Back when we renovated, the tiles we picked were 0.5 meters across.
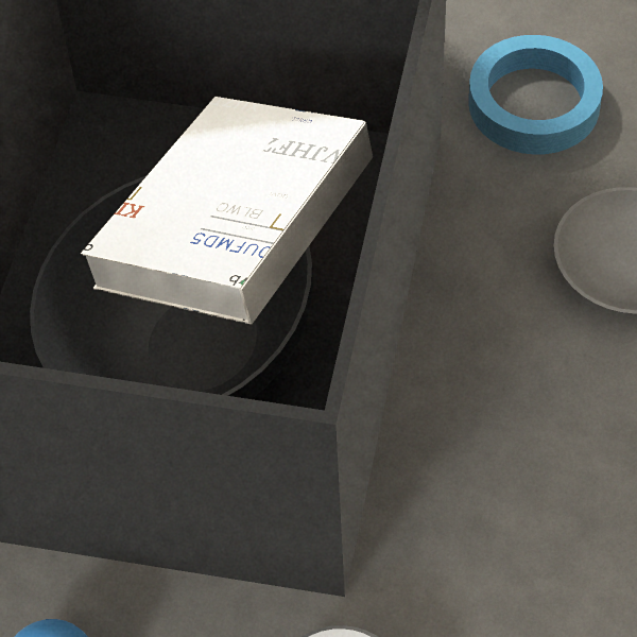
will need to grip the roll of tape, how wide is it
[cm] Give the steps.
Distance from the camera ~ 131.1 cm
Endpoints: (470, 85), (600, 104)
Span in the image = sqrt((600 - 470)**2 + (104 - 85)**2) = 131 px
Focal length ~ 1680 px
True span = distance from the camera * span in the image / focal length = 131.1 * 131 / 1680 = 10.2 cm
